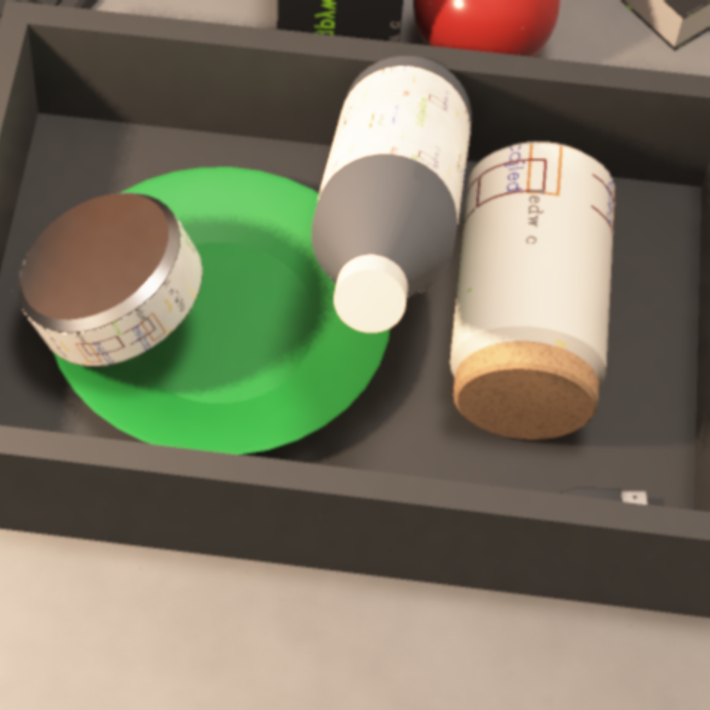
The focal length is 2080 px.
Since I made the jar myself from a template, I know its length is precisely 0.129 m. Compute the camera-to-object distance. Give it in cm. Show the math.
True size ~ 12.9 cm (your figure)
Opposite edges: (524, 438), (539, 143)
Apparent size = sqrt((539 - 524)**2 + (438 - 143)**2) = 295 px
Distance = focal length * true size / apparent size = 2080 * 12.9 / 295 = 91.0 cm
